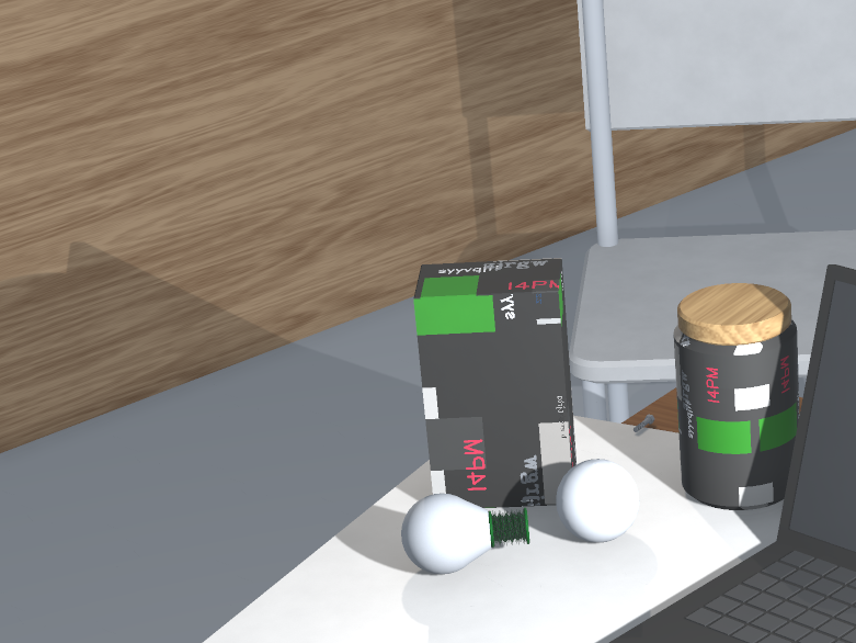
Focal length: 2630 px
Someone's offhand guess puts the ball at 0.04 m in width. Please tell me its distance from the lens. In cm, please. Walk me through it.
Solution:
Physical size ≈ 5.5 cm
Endpoints: (568, 471), (626, 529)
Apparent size = √((626 - 568)² + (529 - 471)²) = 82 px
Distance = focal length · physical size / apparent size = 2630 · 5.5 / 82 = 176.4 cm
